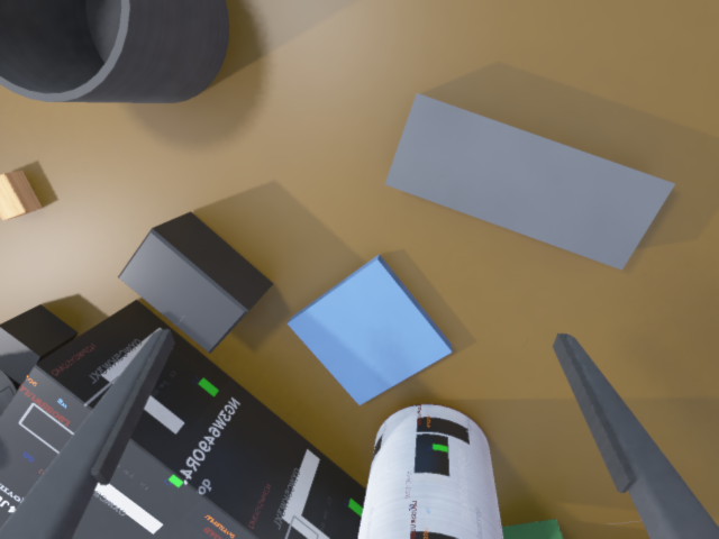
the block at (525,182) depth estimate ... 20 cm.
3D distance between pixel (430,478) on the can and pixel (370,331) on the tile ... 8.4 cm.
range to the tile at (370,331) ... 25.6 cm.
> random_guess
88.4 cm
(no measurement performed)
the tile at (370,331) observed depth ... 25.6 cm.
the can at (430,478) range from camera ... 21.8 cm.
